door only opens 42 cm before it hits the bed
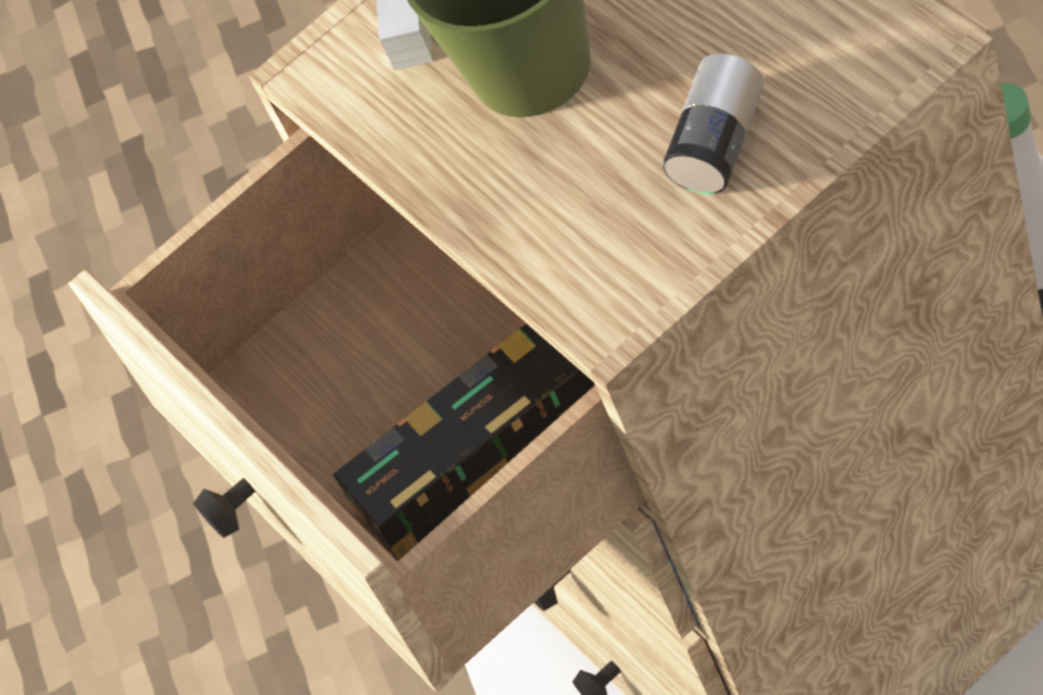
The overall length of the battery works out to 7 cm.
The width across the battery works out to 3 cm.
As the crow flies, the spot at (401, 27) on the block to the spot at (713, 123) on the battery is 19 cm.
